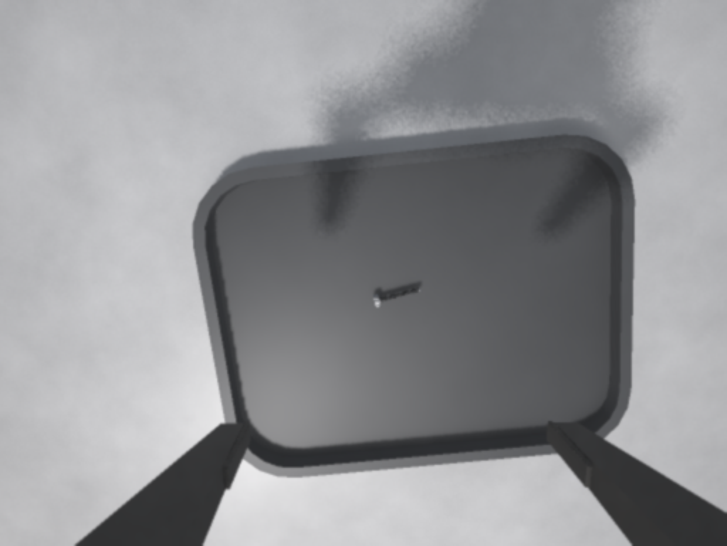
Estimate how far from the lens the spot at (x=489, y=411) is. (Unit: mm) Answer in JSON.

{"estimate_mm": 262}

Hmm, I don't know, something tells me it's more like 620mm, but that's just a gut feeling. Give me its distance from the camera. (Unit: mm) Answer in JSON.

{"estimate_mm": 262}

